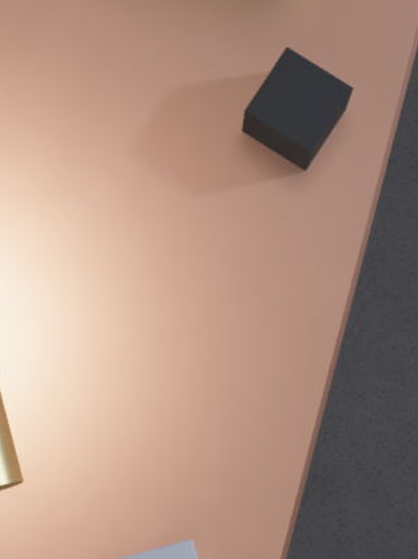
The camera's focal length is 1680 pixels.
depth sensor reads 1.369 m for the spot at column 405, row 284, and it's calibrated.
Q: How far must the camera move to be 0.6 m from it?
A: Going by the figure you gave, it's 0.769 m.
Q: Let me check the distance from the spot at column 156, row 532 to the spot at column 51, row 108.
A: 0.144 m
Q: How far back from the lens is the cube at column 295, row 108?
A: 0.534 m.
